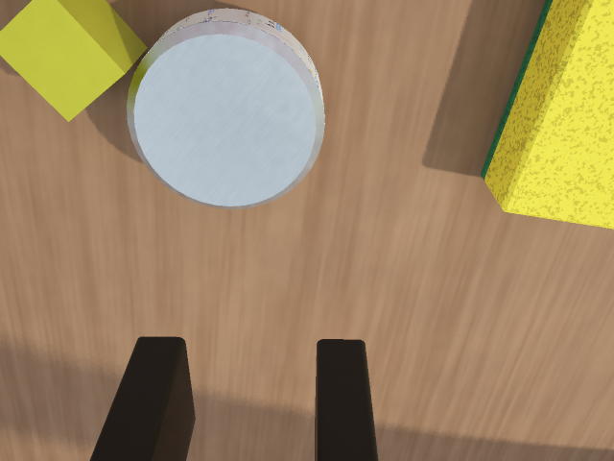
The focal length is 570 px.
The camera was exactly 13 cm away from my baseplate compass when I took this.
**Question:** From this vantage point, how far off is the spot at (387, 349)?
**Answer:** ~36 cm

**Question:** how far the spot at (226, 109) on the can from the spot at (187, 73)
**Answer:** ~2.1 cm

